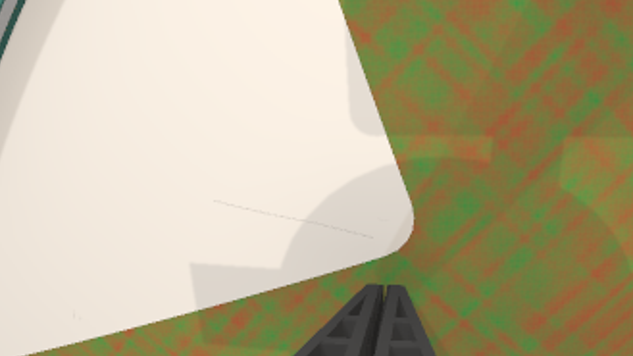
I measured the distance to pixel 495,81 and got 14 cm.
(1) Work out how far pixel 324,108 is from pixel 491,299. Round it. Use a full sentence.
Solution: The vector from pixel 324,108 to pixel 491,299 has a length of 8 cm.
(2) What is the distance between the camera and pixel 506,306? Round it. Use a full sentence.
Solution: The depth of pixel 506,306 is 16 cm.
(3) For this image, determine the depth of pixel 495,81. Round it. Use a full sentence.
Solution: The range from the camera to pixel 495,81 is 14 cm.
